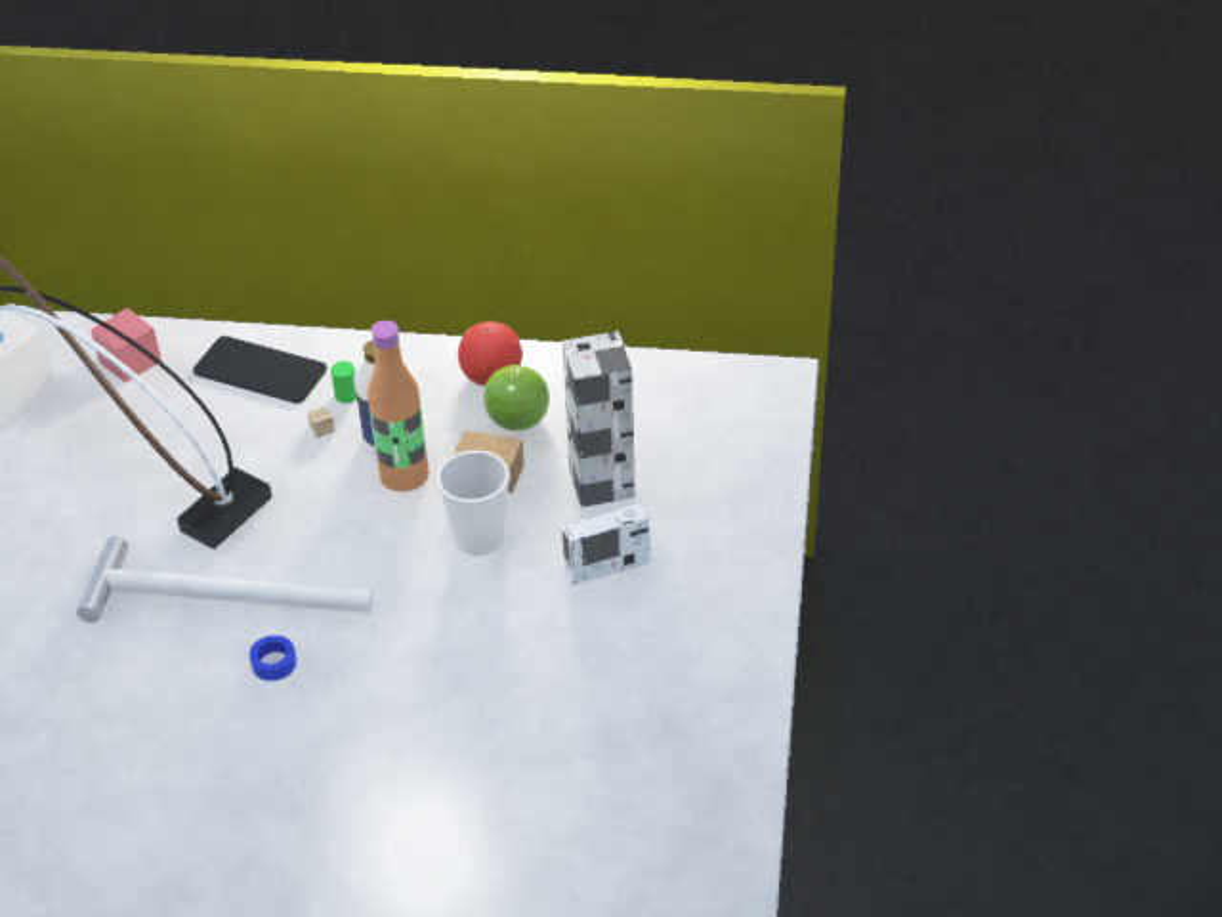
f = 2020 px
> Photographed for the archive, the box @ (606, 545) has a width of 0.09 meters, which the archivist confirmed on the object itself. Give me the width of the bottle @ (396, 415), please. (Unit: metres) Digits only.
0.05
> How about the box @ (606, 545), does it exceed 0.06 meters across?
yes
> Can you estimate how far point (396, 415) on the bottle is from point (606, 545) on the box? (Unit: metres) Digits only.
0.26
